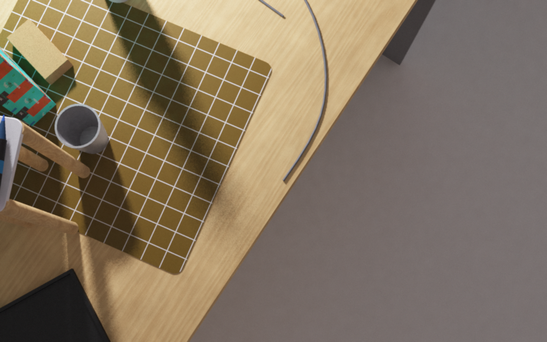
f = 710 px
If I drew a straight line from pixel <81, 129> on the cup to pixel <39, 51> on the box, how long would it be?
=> 13.9 centimetres.
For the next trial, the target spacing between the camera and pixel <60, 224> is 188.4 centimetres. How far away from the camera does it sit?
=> 100.7 centimetres.
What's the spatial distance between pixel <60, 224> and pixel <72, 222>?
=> 6.4 centimetres.
